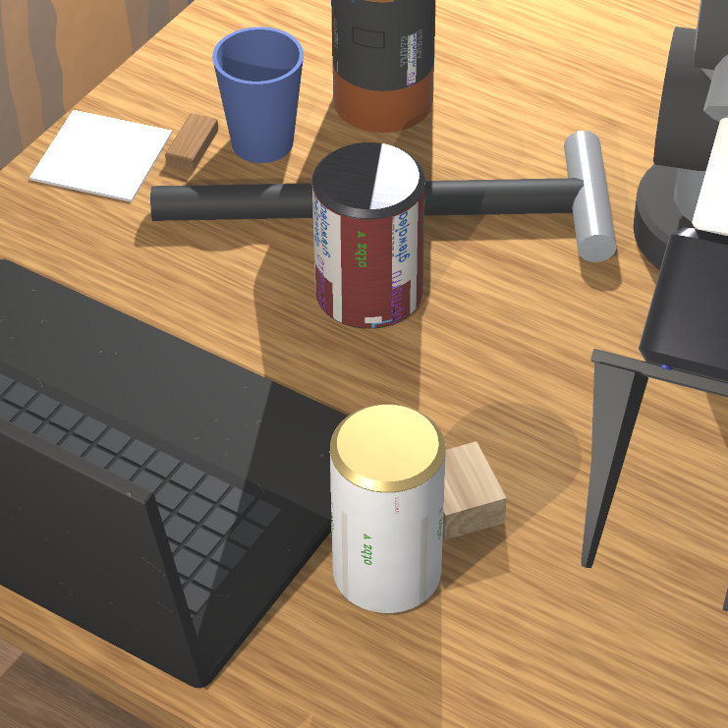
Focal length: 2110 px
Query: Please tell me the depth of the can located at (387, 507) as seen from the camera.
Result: 119.3 centimetres
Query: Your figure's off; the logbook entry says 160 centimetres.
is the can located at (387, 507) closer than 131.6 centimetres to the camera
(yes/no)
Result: No
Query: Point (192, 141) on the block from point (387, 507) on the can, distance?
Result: 60.7 centimetres
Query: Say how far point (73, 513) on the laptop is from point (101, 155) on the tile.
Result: 65.3 centimetres
